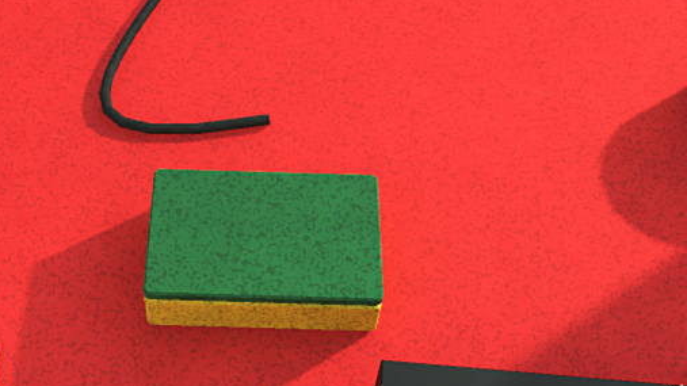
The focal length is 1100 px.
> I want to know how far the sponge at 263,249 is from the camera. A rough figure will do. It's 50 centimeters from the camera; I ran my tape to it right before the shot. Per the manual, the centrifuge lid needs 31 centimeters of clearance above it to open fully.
50 centimeters
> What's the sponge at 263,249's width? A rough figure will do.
7 centimeters
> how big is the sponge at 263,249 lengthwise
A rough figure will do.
11 centimeters
